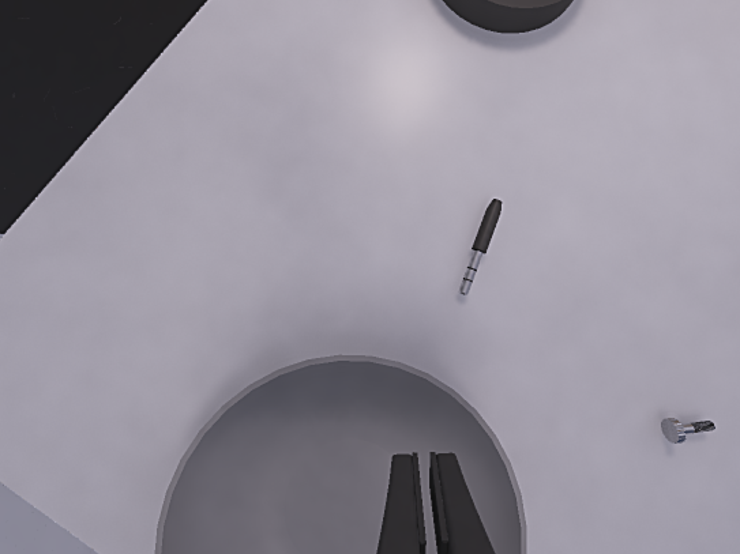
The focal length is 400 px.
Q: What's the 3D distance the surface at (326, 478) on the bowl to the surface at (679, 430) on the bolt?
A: 21.4 cm
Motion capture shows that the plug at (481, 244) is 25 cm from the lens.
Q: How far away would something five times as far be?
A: 125 cm
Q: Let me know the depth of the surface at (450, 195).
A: 26.1 cm
